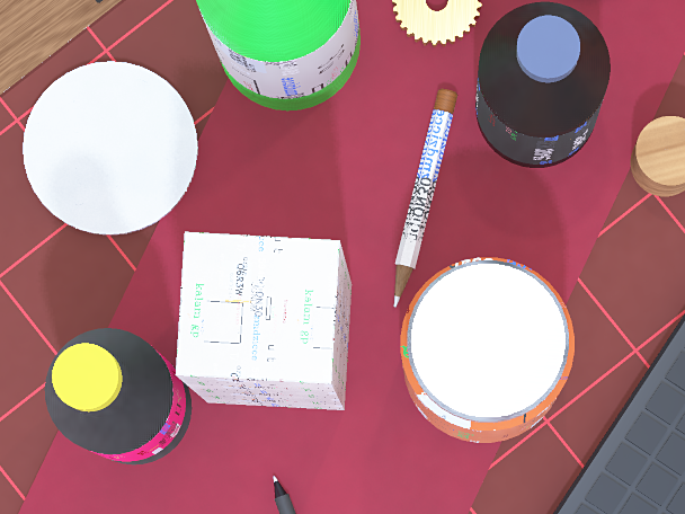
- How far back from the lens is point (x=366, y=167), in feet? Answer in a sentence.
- Point (x=366, y=167) has a depth from the camera of 5.4 ft.
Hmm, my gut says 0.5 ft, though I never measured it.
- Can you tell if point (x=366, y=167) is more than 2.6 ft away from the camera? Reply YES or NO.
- YES
